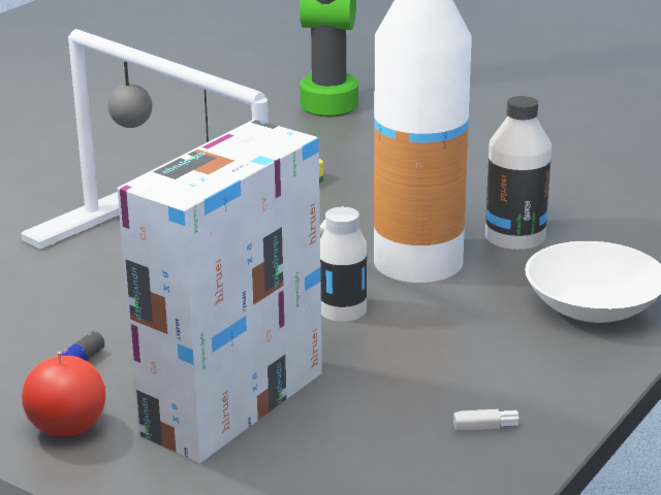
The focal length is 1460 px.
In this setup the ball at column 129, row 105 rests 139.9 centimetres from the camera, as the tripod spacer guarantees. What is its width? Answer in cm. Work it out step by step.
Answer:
Distance ≈ 139.9 cm (given)
Edges: (110, 96), (148, 115)
Size in the image = √((148 − 110)² + (115 − 96)²) = 42 px
True size = distance × size in the image / focal length = 139.9 × 42 / 1460 = 4.0 cm
